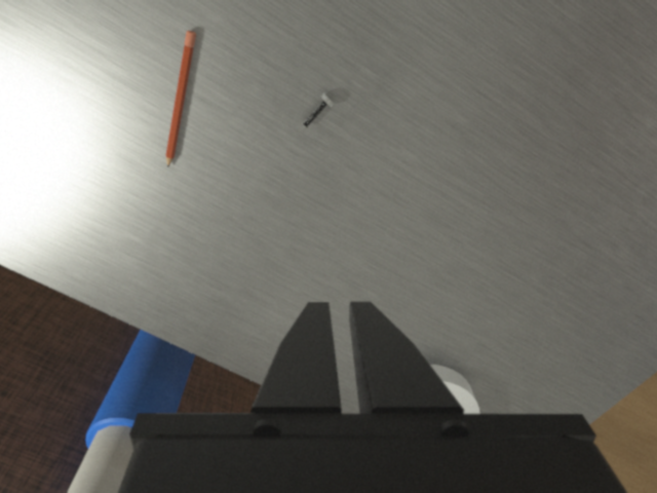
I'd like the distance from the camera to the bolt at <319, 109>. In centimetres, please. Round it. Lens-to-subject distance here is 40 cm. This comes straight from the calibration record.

40 cm

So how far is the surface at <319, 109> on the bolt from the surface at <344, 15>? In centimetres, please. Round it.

7 cm

